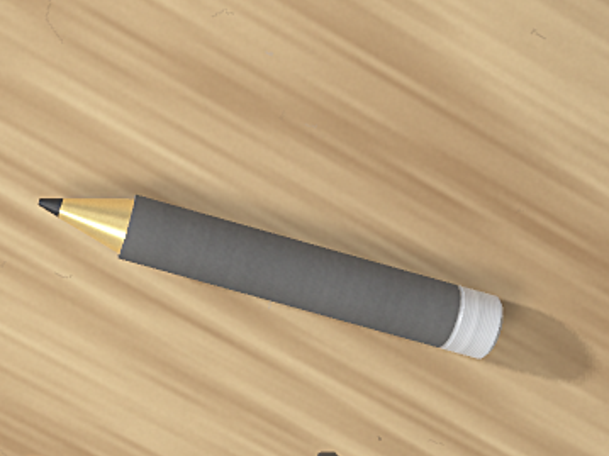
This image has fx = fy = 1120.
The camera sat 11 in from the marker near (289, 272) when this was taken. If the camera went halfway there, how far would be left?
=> 5.5 in
